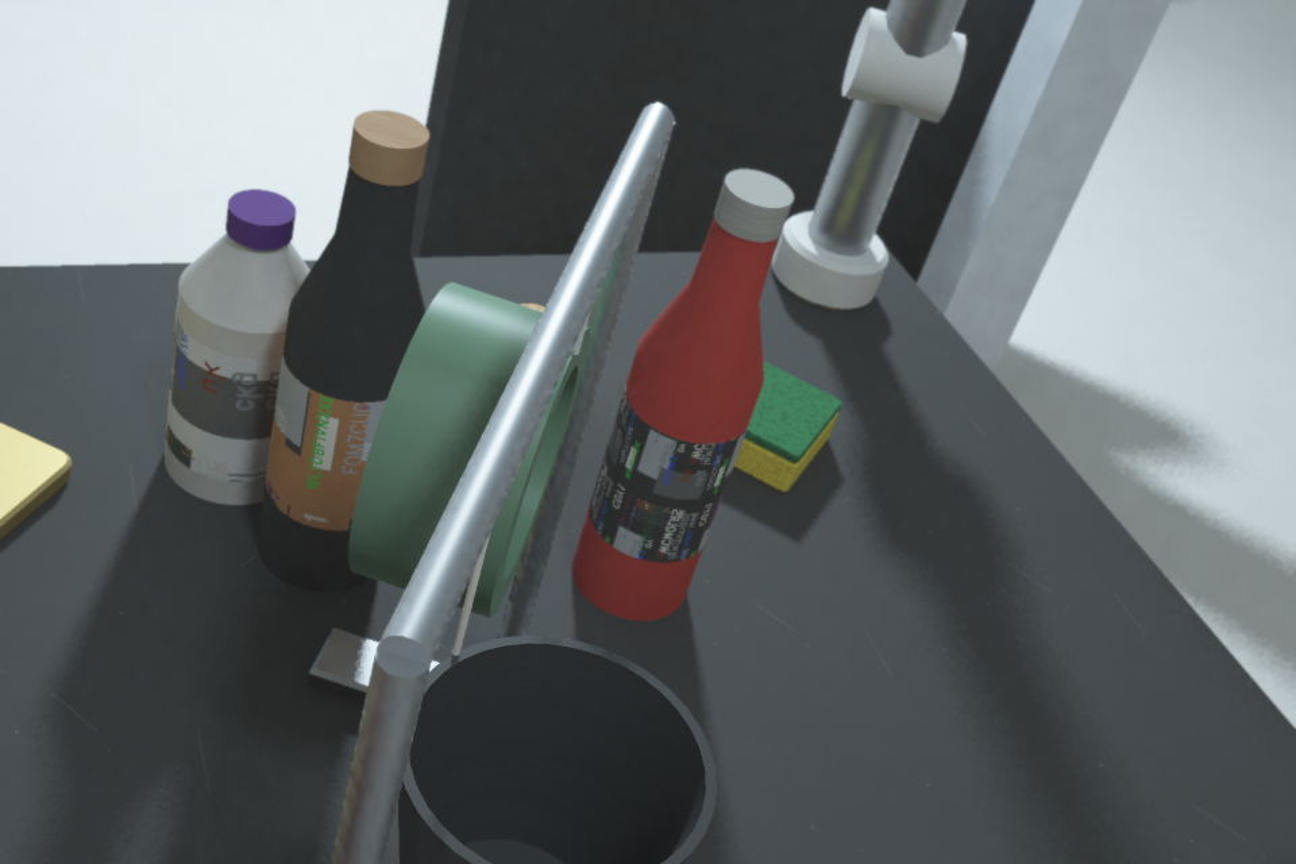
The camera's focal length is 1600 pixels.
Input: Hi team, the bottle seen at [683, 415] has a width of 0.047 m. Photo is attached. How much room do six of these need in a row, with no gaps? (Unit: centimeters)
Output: 28.2 centimeters.
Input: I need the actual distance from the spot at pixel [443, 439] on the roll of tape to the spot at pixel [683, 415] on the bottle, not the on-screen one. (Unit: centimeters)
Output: 19.4 centimeters.
